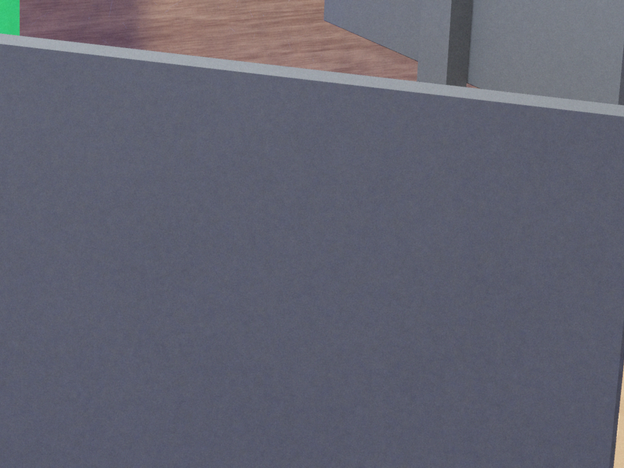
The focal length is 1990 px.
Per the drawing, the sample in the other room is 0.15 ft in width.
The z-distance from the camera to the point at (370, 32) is 7.2 ft.
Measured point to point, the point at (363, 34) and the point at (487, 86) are 0.8 ft apart.
